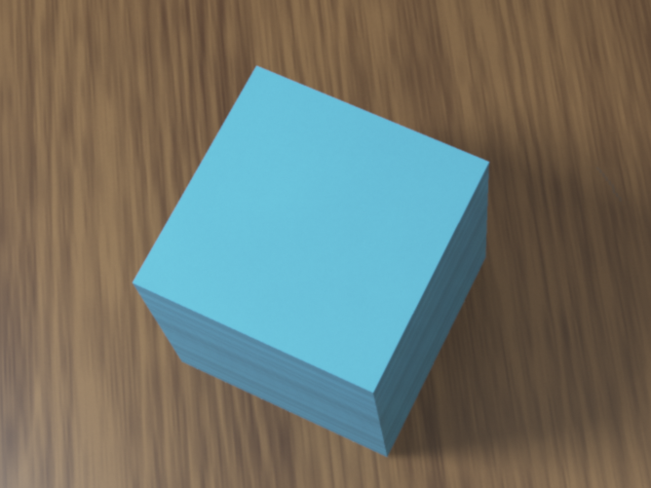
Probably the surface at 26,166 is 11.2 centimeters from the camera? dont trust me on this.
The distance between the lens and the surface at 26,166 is 33.7 centimeters.
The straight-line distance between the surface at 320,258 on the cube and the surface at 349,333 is 1.6 centimeters.
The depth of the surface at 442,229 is 26.8 centimeters.
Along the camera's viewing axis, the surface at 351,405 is 27.6 centimeters out.
